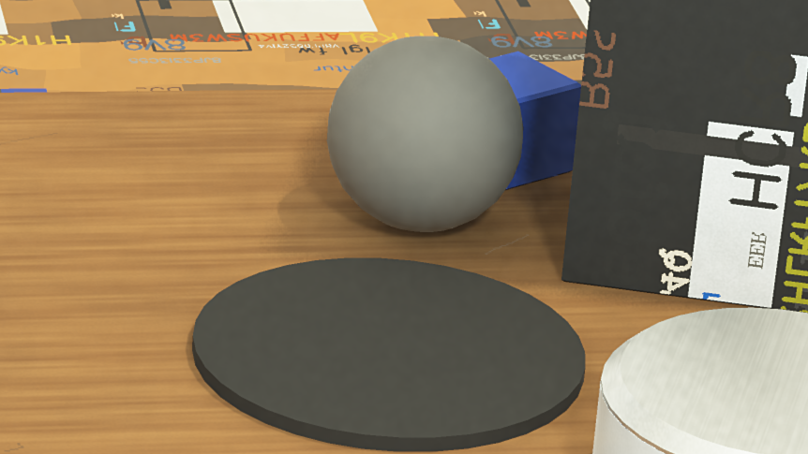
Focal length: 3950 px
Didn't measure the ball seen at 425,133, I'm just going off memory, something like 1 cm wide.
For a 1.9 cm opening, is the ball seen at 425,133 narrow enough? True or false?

false

